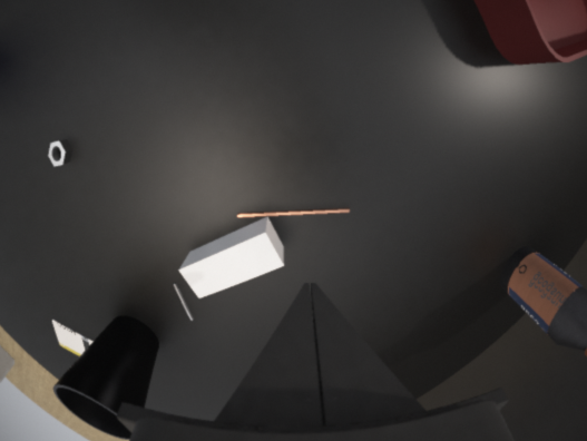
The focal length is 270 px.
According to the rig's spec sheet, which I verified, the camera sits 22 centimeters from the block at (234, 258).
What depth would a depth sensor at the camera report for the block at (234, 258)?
22 centimeters
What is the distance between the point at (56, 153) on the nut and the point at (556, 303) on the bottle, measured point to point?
About 56 centimeters
